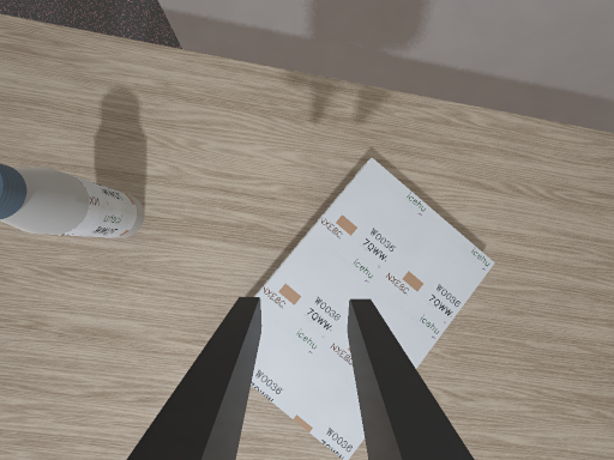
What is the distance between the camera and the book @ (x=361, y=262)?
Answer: 10.3 in
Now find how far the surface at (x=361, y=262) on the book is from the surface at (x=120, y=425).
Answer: 10.3 in
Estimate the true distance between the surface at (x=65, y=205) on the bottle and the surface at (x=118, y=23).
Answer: 45.7 in
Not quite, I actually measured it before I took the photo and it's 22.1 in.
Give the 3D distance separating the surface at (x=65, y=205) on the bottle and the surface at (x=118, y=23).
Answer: 22.1 in
